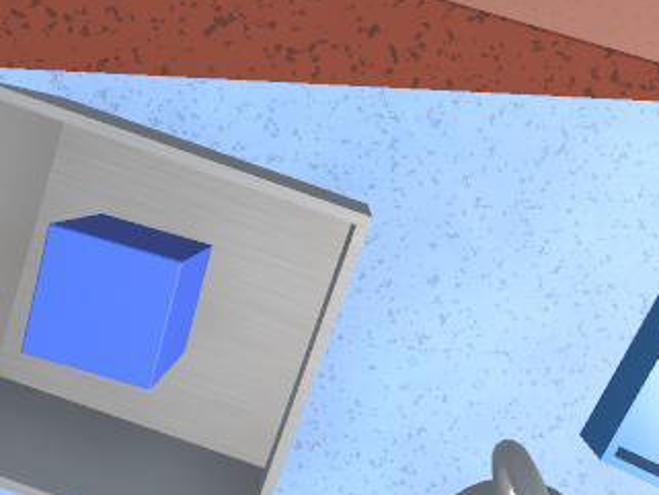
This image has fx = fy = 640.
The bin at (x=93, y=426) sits 25.2 centimetres from the camera.
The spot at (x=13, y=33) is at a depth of 25.1 centimetres.
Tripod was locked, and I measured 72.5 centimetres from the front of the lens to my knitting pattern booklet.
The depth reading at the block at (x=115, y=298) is 21.2 centimetres.
